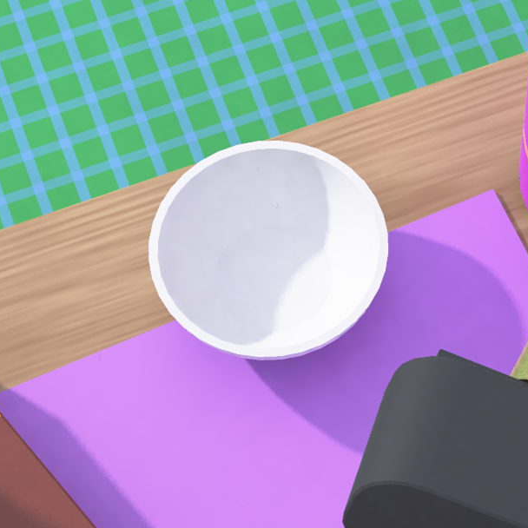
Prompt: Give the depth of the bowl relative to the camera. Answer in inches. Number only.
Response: 28.1

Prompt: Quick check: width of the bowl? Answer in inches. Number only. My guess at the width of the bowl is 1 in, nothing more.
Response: 3.2

